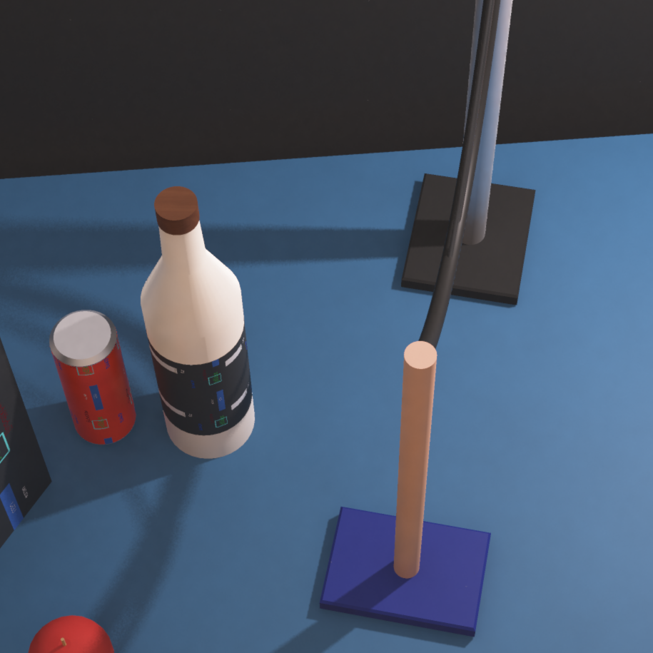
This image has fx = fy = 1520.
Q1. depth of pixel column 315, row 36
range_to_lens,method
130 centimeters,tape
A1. 130 centimeters

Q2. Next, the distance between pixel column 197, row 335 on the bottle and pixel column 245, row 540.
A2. 19 centimeters

